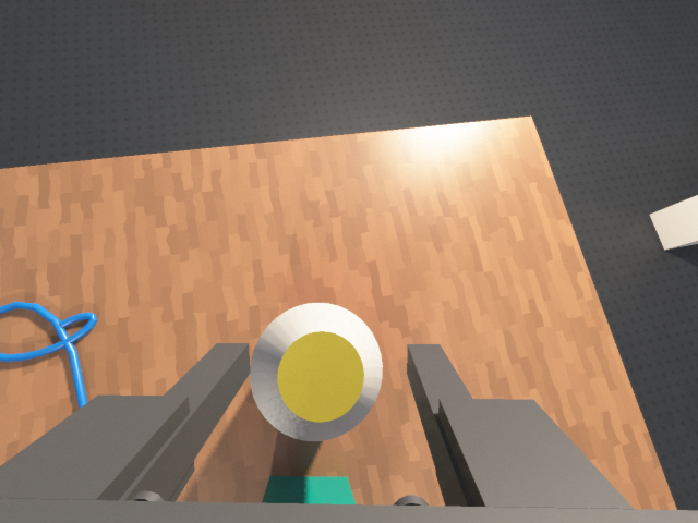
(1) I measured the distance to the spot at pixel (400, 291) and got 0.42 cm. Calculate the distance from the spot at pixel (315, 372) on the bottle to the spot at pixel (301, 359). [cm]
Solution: About 0.7 cm.
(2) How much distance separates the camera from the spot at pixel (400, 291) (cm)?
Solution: It looks closer to 29.4 cm, so I'd double-check that 0.42 cm.
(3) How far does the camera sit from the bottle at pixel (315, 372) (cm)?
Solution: 11.8 cm.
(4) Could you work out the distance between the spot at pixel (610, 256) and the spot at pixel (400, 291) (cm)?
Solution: Around 129.1 cm.
